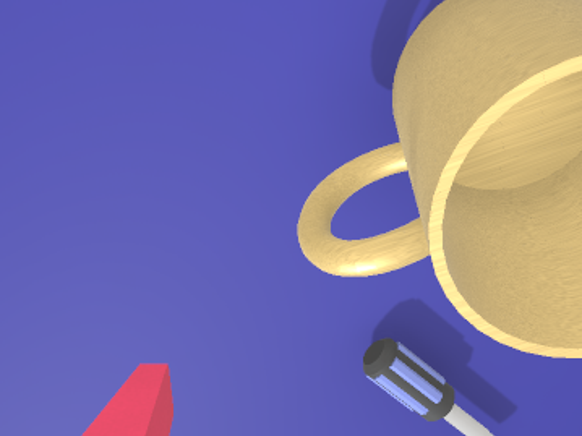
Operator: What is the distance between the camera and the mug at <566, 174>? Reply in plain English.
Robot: The distance between the lens and the mug at <566, 174> is 240 mm.
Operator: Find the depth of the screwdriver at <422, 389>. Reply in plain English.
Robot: The screwdriver at <422, 389> has a depth from the camera of 277 mm.
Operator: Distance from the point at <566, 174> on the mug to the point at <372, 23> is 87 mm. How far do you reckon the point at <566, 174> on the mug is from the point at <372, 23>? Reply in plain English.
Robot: From the point at <566, 174> on the mug to the point at <372, 23> it is 87 mm.
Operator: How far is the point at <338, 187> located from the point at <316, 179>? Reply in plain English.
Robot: Going straight from the point at <338, 187> to the point at <316, 179> covers 39 mm.
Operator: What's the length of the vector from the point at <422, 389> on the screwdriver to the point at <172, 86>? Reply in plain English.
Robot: A string stretched from the point at <422, 389> on the screwdriver to the point at <172, 86> would measure 156 mm.
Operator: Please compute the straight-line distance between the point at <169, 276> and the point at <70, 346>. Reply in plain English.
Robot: The vector from the point at <169, 276> to the point at <70, 346> has a length of 61 mm.
